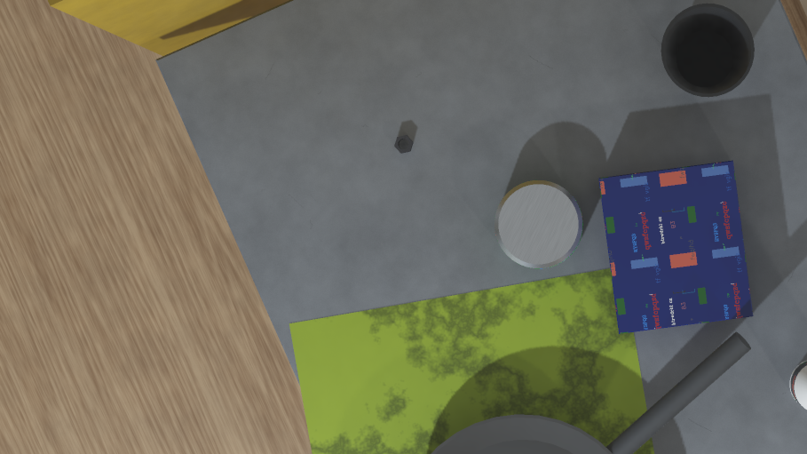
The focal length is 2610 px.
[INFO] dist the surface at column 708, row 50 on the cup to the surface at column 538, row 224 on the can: 0.24 m.
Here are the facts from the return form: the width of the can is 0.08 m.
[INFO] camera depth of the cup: 2.4 m.
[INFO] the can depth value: 2.38 m.
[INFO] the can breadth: 0.08 m.
